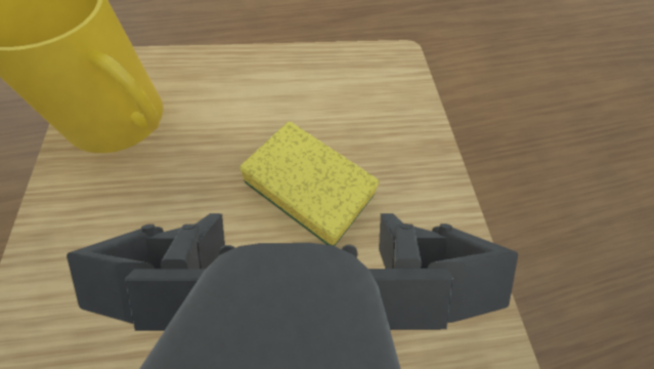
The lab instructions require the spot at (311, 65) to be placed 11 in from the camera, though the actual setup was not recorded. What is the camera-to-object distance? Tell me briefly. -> Estimated at 14.7 in.
